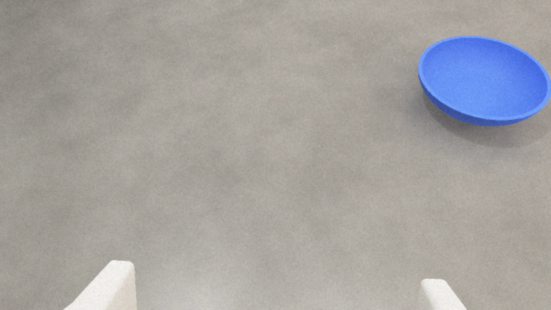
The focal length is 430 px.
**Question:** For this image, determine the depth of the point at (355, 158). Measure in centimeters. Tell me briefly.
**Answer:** The scene depth at the point at (355, 158) is 31.9 centimeters.

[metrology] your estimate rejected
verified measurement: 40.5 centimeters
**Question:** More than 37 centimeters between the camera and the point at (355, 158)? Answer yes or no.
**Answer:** Yes.

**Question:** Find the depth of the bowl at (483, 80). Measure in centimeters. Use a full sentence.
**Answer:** The distance from the camera to the bowl at (483, 80) is 45.8 centimeters.

